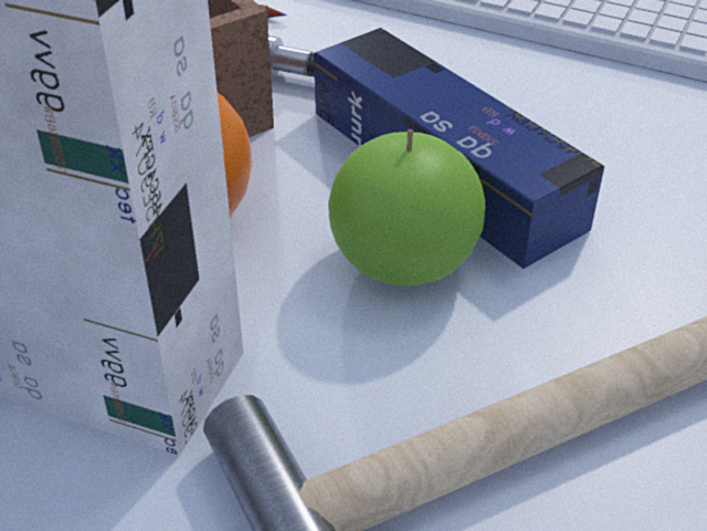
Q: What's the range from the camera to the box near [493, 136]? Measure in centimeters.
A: Seen from the camera, the box near [493, 136] lies at a depth of 49.6 cm.
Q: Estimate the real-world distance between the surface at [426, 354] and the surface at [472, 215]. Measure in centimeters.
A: The 3D distance between the surface at [426, 354] and the surface at [472, 215] comes to 6.6 cm.
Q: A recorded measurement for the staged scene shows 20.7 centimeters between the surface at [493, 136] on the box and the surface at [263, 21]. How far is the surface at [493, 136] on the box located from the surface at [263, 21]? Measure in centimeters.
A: A straight line from the surface at [493, 136] on the box to the surface at [263, 21] would be 20.7 cm long.
